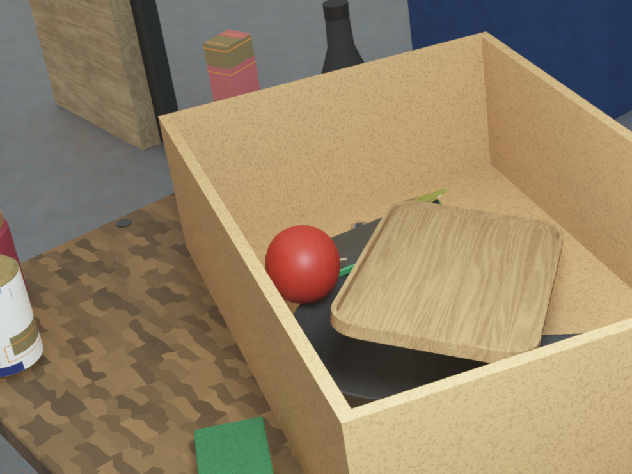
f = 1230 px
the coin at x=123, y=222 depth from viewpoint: 152.1 centimeters
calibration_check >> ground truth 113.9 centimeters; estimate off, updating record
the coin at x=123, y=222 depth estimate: 113.9 centimeters
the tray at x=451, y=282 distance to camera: 84.3 centimeters
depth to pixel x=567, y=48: 249.4 centimeters
